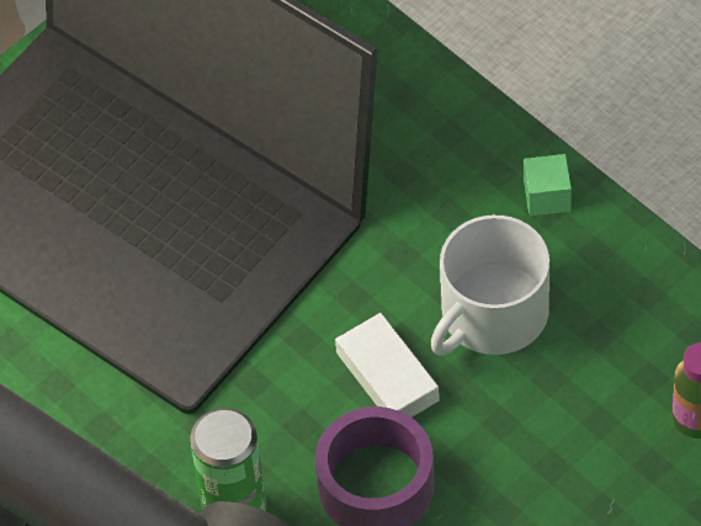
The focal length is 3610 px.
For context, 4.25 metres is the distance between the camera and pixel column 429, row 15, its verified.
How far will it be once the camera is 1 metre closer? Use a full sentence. That would be 3.25 metres.
